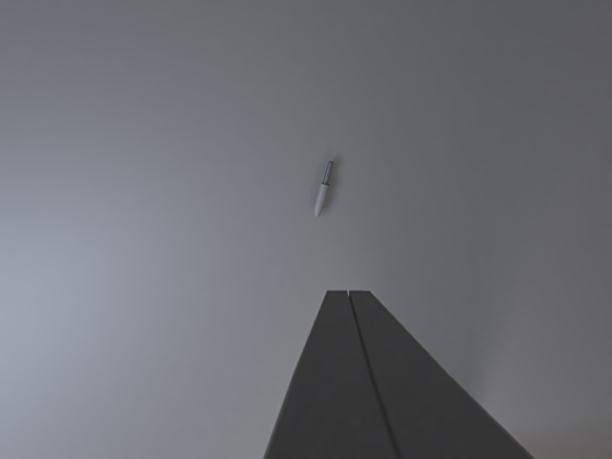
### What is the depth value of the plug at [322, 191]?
About 286 mm

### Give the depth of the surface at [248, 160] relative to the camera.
About 288 mm

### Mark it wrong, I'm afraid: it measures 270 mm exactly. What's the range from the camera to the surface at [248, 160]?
270 mm

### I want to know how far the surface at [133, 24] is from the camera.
About 246 mm

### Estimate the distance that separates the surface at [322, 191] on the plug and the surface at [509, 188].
About 137 mm

